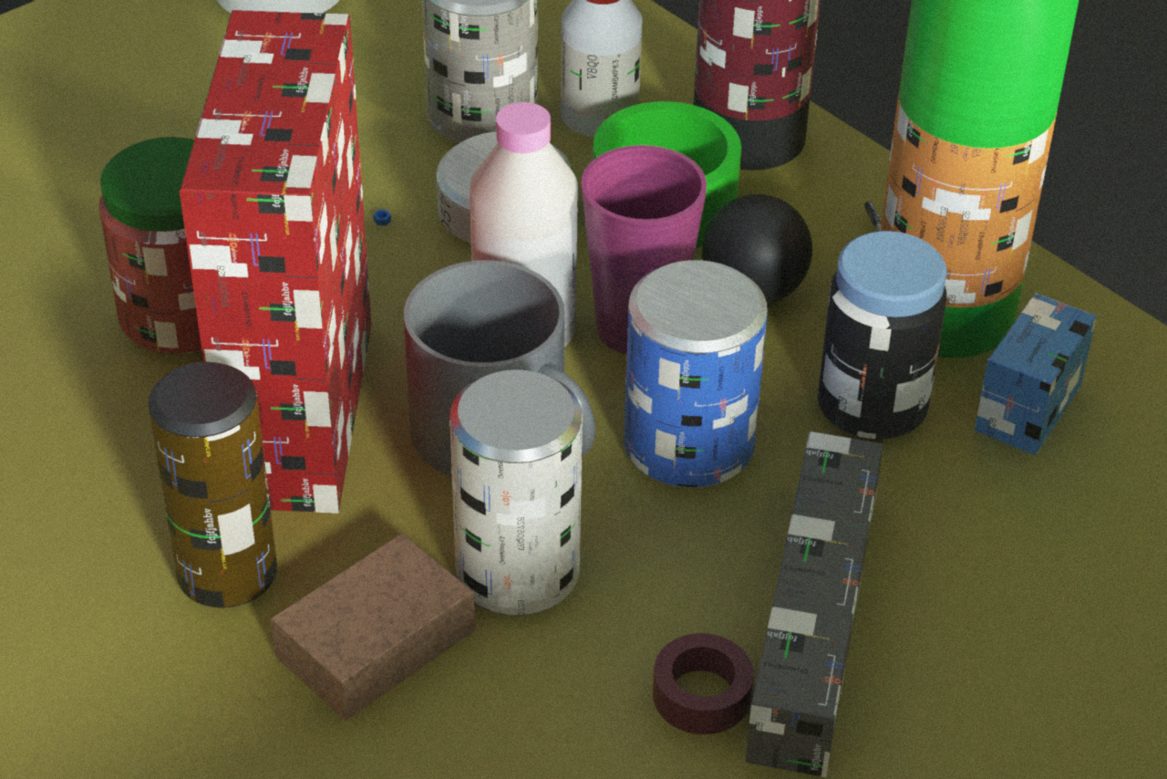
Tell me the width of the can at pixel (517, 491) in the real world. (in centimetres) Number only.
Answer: 6.4
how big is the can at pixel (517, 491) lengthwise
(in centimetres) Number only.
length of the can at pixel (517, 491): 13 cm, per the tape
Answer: 13
